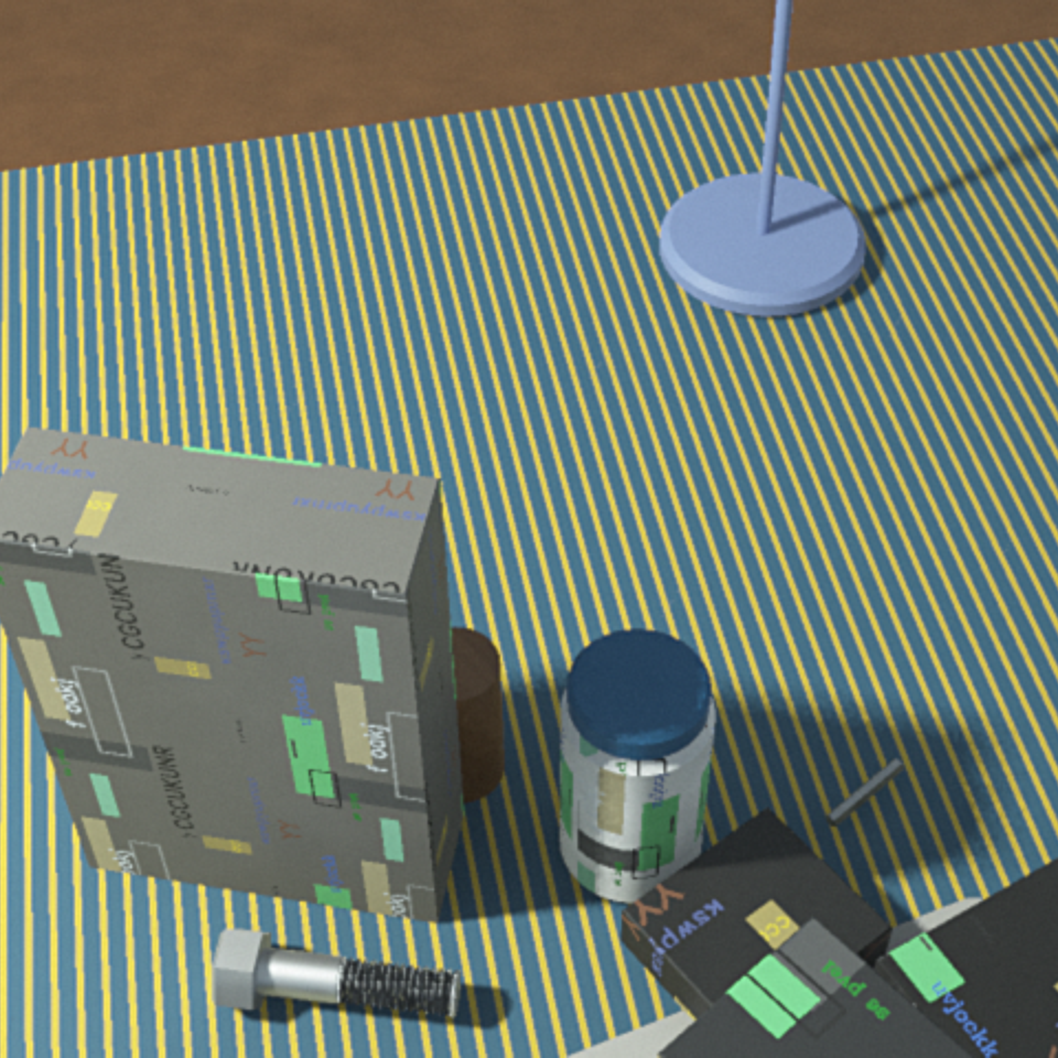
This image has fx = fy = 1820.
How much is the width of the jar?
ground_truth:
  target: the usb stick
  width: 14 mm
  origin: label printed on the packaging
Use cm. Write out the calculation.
Depth ~ 74.3 cm
Edge pixels: (560, 765), (708, 765)
Size in pixels = 708 - 560 = 148 px
Physical size = depth * size in pixels / focal length = 74.3 * 148 / 1820 = 6.0 cm
